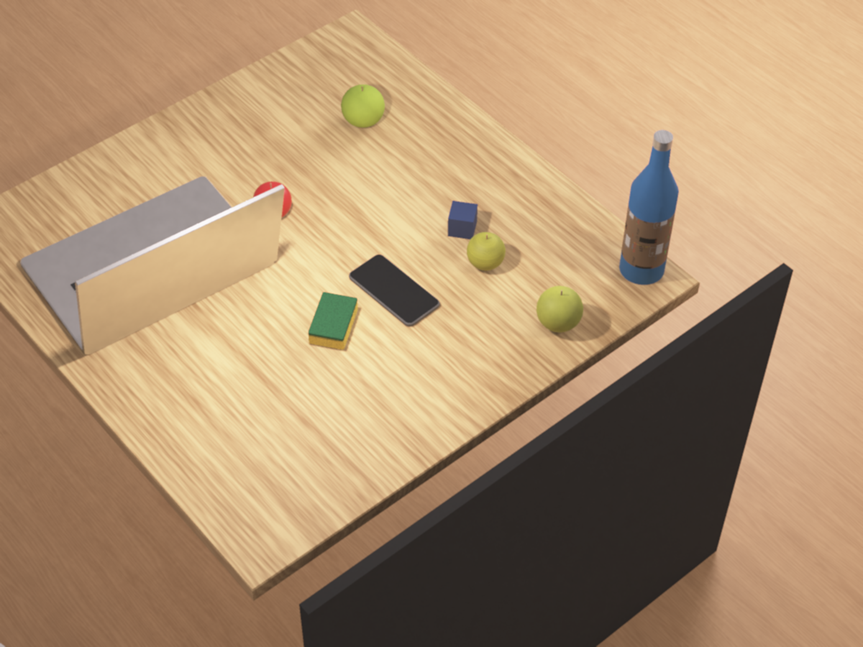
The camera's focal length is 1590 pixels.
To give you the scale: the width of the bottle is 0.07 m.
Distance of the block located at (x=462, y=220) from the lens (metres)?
2.54 m.

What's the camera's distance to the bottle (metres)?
2.4 m.

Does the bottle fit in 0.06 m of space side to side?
No.

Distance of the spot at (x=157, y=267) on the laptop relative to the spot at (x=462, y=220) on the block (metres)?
0.51 m.

